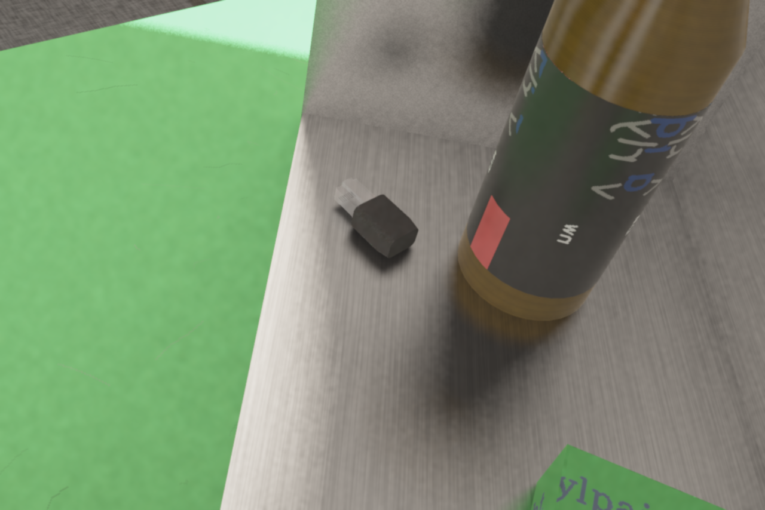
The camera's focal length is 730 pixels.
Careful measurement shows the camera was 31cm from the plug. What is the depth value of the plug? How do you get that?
Depth ~ 31.0 cm (as stated)
So the depth is 31.0 cm.
